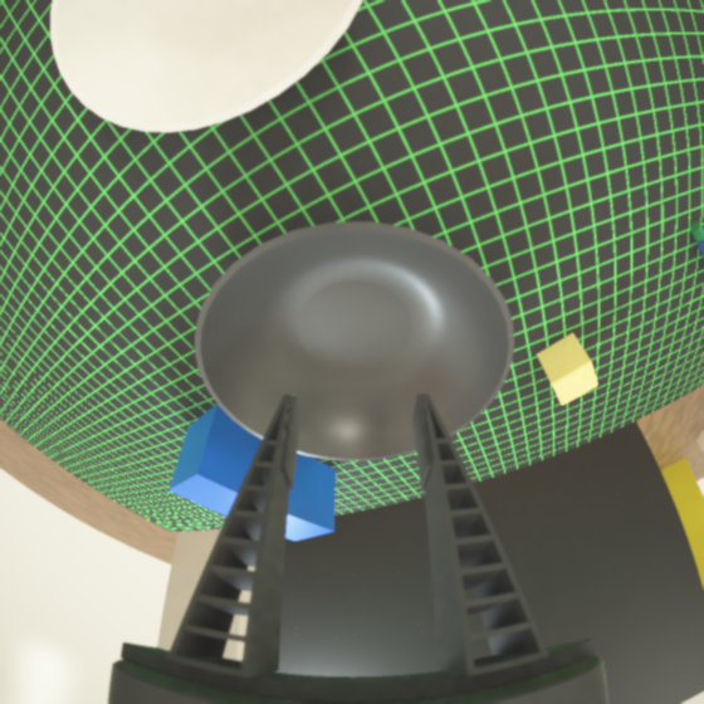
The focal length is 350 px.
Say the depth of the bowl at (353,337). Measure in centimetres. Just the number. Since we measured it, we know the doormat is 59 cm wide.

20.4

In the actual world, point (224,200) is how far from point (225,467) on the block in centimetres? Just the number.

17.5

